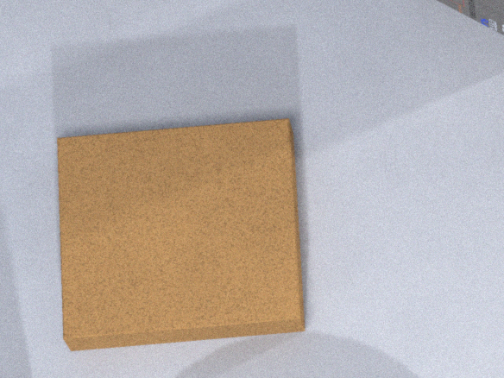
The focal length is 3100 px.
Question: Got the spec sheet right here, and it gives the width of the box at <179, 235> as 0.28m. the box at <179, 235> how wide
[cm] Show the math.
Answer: Physical span ~ 28.0 cm (as stated)
There's nothing to calculate: the width is 28.0 cm.
